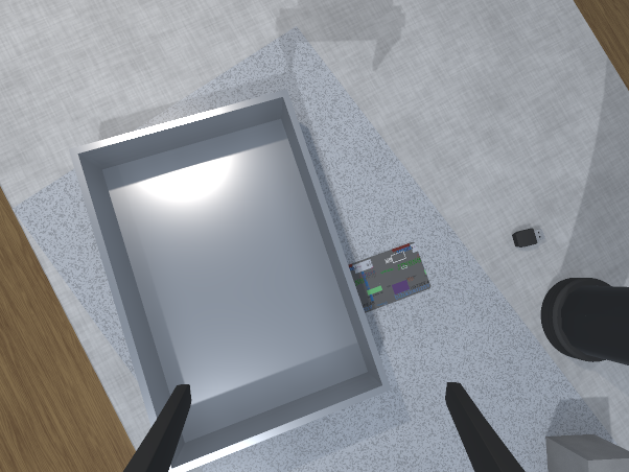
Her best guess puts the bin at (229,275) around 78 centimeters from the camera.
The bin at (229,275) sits 40.3 centimeters from the camera.
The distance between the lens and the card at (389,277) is 42.5 centimeters.
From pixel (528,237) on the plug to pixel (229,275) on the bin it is 33.1 centimeters.
